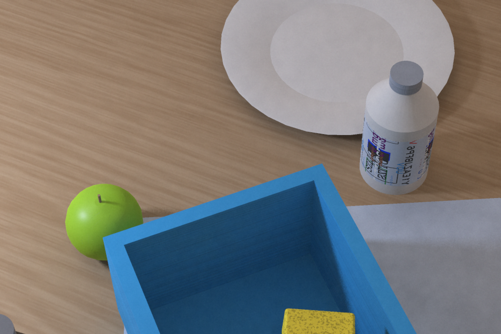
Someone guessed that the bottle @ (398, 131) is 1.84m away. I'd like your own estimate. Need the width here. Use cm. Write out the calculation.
Depth ≈ 108.9 cm
Endpoints: (364, 121), (434, 133)
Size in pixels = √((434 - 364)² + (133 - 121)²) = 71 px
Focal length ≈ 1170 px
True size = depth · size in pixels / focal length = 108.9 · 71 / 1170 = 6.6 cm
